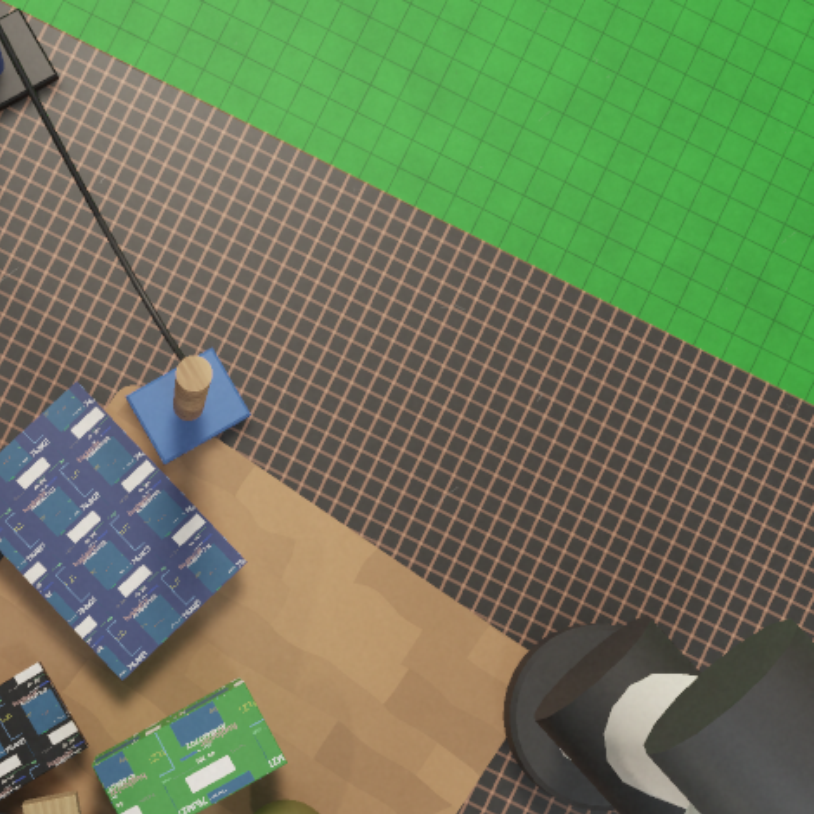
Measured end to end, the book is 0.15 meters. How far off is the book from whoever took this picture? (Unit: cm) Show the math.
True size = 15.0 cm (as stated)
Edges: (14, 440), (184, 620)
Apparent size = √((184 - 14)² + (620 - 440)²) = 248 px
Focal length ≈ 1970 px
Distance from the camera = focal length × true size / apparent size = 1970 × 15.0 / 248 = 119.2 cm
